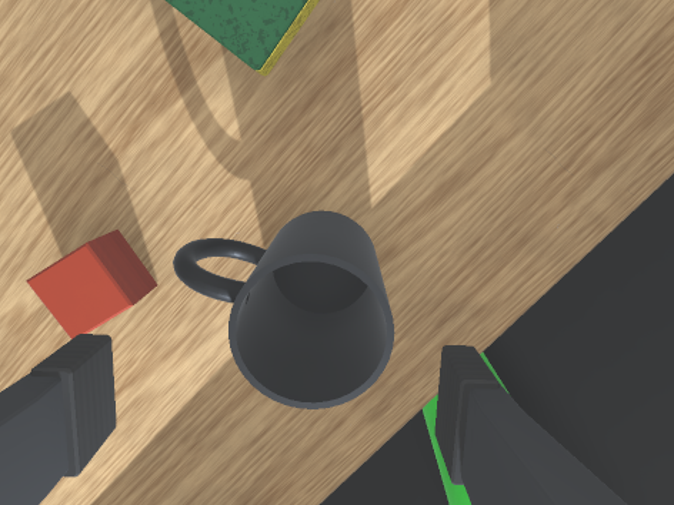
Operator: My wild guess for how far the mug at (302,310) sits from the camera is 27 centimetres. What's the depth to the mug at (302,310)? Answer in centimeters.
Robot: 31.1 centimetres
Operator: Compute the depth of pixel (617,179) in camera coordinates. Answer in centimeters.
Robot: 29.7 centimetres
